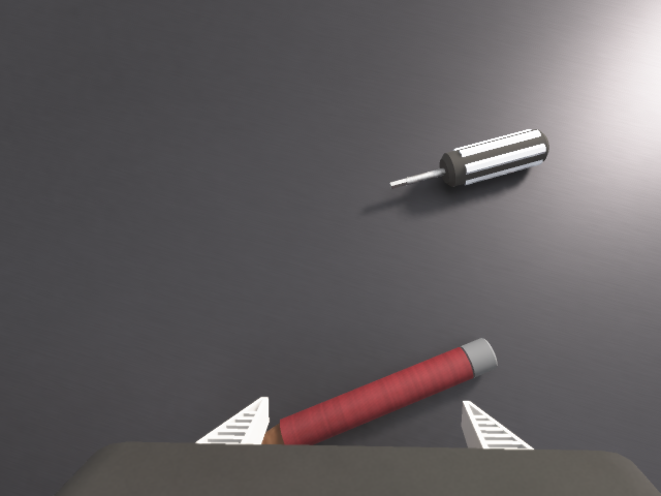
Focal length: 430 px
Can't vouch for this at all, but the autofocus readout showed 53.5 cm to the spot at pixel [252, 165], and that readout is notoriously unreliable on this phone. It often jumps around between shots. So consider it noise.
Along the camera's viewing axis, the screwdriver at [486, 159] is 25.2 cm out.
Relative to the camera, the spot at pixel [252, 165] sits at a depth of 28.5 cm.
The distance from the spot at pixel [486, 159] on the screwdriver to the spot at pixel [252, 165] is 14.7 cm.
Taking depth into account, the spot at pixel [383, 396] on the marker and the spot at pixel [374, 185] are 12.9 cm apart.
